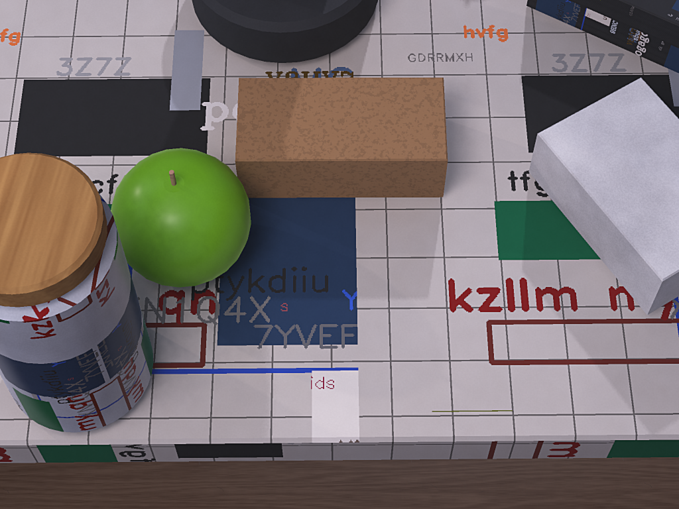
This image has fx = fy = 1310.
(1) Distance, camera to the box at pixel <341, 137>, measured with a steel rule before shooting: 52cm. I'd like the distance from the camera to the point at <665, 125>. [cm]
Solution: 52.2
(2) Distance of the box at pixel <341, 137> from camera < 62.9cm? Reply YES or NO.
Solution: YES
